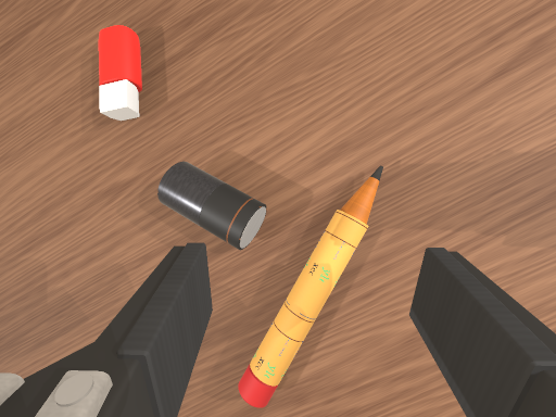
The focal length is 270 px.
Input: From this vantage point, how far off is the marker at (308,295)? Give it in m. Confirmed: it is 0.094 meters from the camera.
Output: 0.094 meters
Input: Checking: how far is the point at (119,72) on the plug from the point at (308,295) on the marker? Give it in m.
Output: Approximately 0.122 meters
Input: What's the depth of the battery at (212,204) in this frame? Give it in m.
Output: Approximately 0.097 meters
